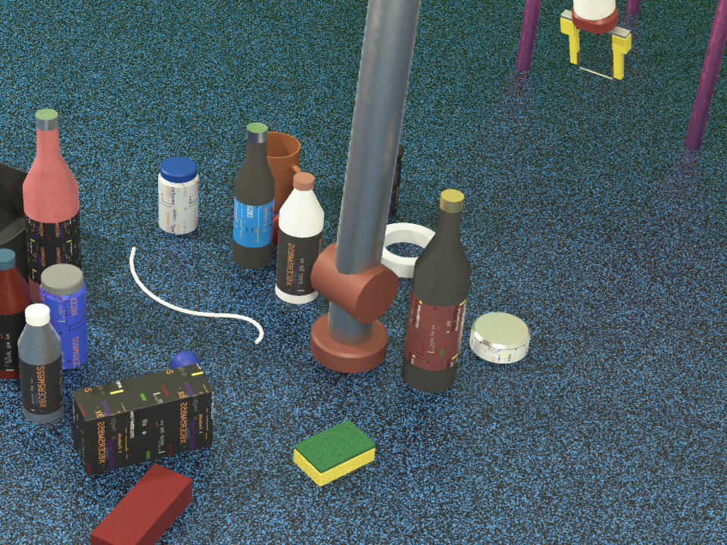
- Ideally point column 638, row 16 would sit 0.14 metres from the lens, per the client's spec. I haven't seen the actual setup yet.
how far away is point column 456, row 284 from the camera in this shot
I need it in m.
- About 1.98 metres
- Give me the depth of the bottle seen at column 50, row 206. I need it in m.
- About 2.06 metres
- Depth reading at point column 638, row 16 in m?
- About 3.1 metres
